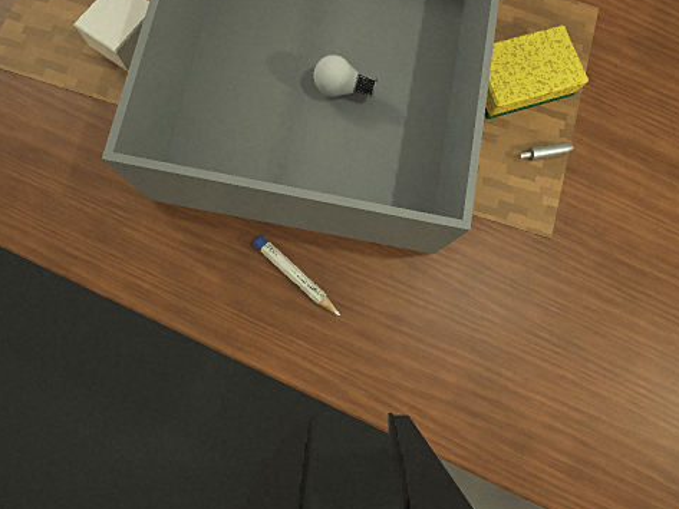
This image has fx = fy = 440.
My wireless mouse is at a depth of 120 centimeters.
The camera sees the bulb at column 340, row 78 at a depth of 36.4 centimeters.
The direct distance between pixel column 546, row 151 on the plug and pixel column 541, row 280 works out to 11.3 centimeters.
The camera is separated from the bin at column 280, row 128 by 38.4 centimeters.
